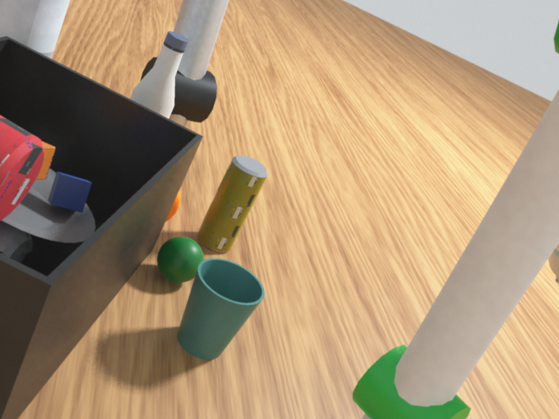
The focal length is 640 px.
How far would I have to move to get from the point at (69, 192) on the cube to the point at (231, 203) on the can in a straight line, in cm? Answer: 25 cm.
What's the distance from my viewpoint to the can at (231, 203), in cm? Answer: 86.3 cm.
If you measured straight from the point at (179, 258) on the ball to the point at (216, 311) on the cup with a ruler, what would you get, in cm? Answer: 12.6 cm.
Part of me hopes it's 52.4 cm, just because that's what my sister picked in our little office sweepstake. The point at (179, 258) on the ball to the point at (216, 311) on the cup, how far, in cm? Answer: 12.6 cm.
